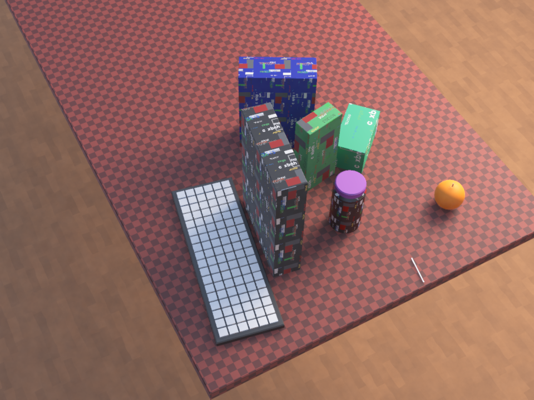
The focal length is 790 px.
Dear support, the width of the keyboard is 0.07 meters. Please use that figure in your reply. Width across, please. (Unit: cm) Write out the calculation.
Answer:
True size ≈ 7.0 cm (your figure)
No estimate is needed, so the answer is 7.0 cm.
